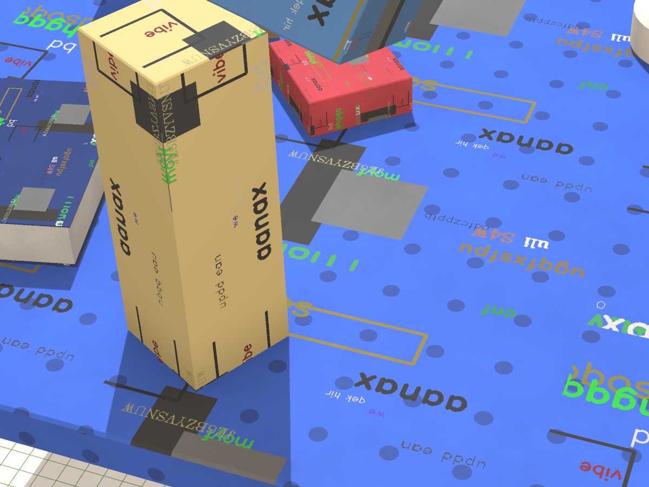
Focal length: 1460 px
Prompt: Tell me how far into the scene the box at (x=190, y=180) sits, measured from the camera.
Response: around 28.6 in

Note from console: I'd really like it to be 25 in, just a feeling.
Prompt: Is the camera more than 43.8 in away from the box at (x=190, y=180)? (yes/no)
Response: no

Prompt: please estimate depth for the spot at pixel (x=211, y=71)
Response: around 27.6 in

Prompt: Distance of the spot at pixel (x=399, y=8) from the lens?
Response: around 24.1 in

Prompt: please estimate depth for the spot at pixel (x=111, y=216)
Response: around 31.3 in

